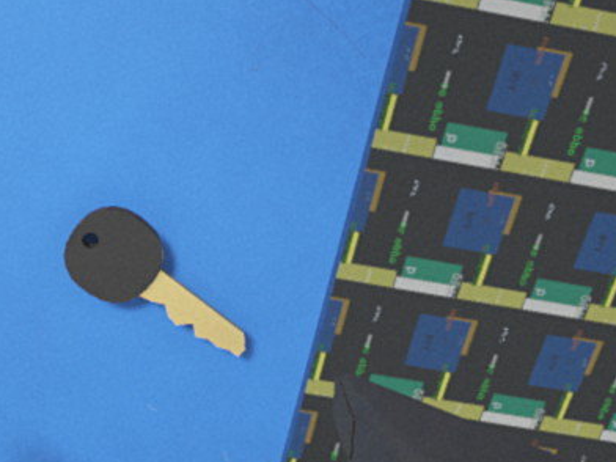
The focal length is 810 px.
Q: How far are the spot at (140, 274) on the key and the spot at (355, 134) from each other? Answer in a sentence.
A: From the spot at (140, 274) on the key to the spot at (355, 134) it is 5.8 cm.
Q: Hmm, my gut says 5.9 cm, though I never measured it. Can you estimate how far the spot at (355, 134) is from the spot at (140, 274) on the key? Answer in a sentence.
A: The vector from the spot at (140, 274) on the key to the spot at (355, 134) has a length of 5.8 cm.
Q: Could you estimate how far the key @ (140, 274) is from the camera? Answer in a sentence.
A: Relative to the camera, the key @ (140, 274) sits at a depth of 18.5 cm.
